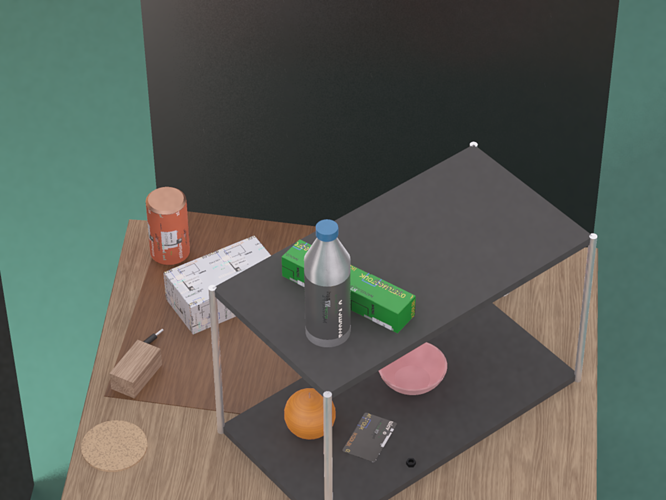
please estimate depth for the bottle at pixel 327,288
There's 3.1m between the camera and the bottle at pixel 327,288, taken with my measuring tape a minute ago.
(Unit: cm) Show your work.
Distance ≈ 310.0 cm (as stated)
Answer: 310.0 cm
